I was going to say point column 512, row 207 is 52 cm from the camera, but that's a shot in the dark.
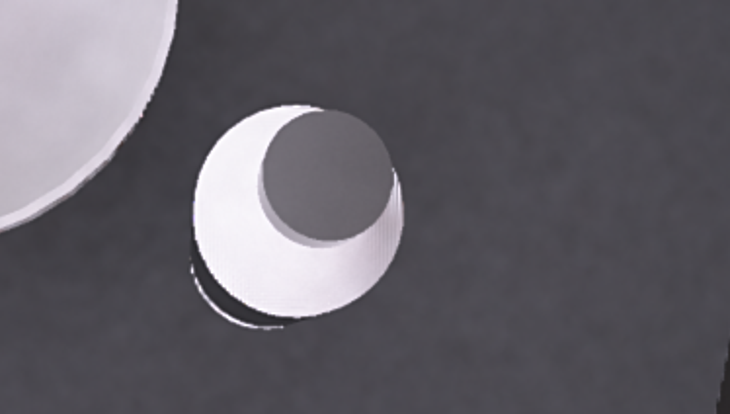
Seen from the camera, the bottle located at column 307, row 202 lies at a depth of 20 cm.
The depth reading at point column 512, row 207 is 38 cm.
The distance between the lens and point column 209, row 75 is 36 cm.
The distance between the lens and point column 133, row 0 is 33 cm.
